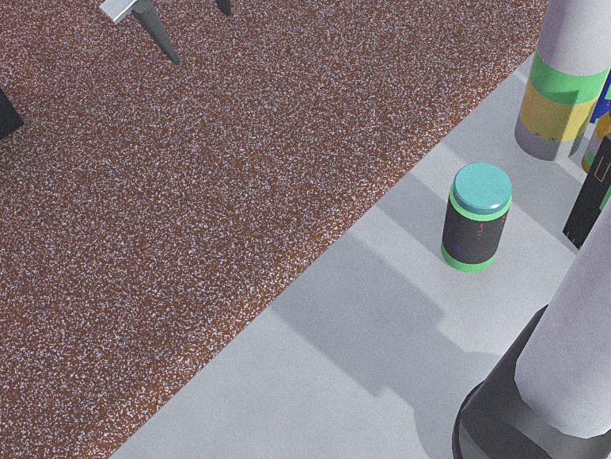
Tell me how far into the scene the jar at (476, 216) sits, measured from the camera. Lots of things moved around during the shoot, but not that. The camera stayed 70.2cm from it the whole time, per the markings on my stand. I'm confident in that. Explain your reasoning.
Depth = 70.2 cm, as given
There's nothing to calculate: the depth is 70.2 cm.
